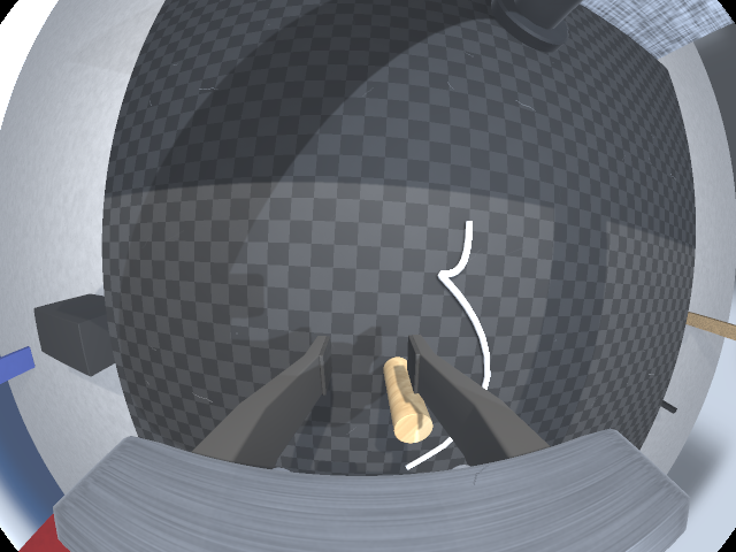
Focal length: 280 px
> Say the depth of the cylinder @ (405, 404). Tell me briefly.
Estimated at 0.145 m.
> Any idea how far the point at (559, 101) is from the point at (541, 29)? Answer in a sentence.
That's roughly 0.082 m.
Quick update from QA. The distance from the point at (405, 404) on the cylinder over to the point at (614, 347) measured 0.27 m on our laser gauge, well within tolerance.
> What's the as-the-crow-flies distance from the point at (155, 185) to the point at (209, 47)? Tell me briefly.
0.145 m
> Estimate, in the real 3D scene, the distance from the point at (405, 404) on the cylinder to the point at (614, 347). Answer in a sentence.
You said it's 0.27 m.
